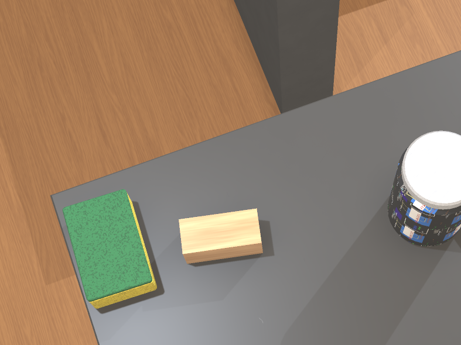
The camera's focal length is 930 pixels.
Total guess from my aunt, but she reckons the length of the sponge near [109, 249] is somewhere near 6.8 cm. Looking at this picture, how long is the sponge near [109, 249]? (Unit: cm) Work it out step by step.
Distance from the camera ≈ 100.3 cm
Edge pixels: (93, 198), (123, 299)
Apparent size = √((123 − 93)² + (299 − 198)²) = 105 px
Physical size = distance from the camera × apparent size ÷ focal length = 100.3 × 105 ÷ 930 = 11.3 cm
